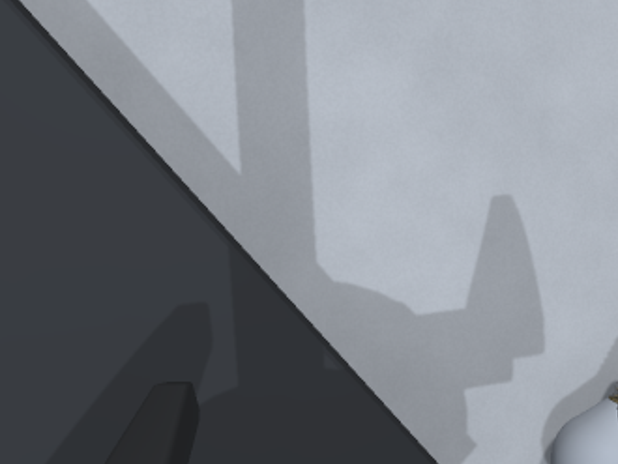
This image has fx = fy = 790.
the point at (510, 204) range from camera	7.7 inches
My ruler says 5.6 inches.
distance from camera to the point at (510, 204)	5.6 inches
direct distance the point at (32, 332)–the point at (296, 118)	2.2 inches
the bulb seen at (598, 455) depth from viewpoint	5.3 inches
